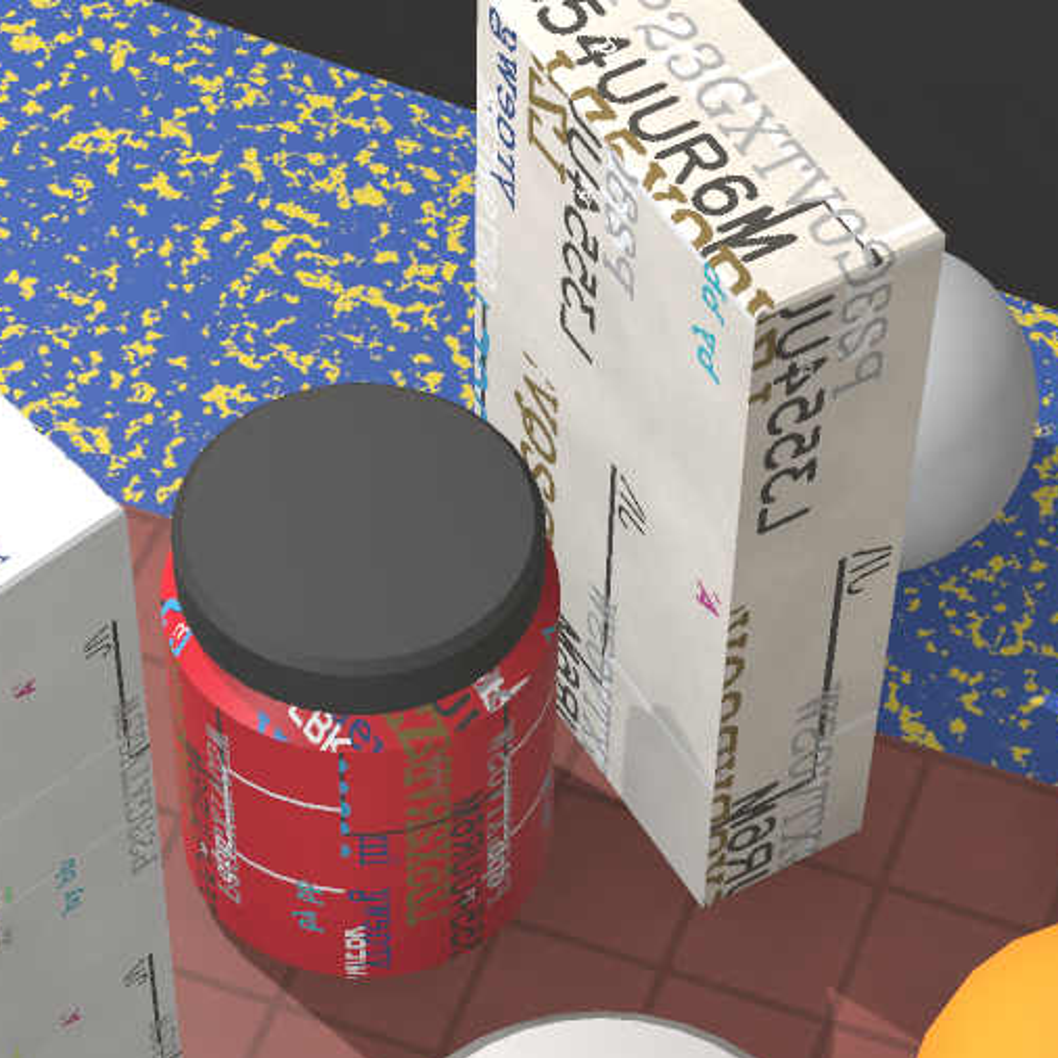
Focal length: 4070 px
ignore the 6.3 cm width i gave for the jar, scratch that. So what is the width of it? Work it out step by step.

Distance: about 70.6 cm
Opposite edges: (168, 679), (557, 679)
Size in the image = 557 - 168 = 389 px
Real size = distance * size in the image / focal length = 70.6 * 389 / 4070 = 6.7 cm
